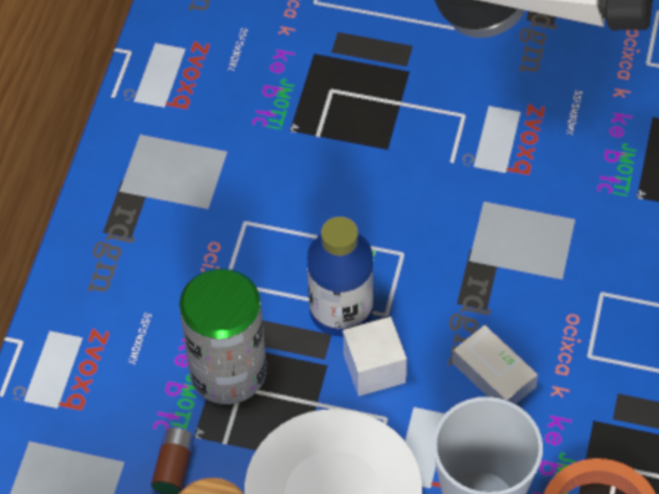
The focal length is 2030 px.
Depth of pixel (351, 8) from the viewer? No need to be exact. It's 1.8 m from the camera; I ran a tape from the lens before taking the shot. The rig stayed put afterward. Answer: It's 1.8 m away.
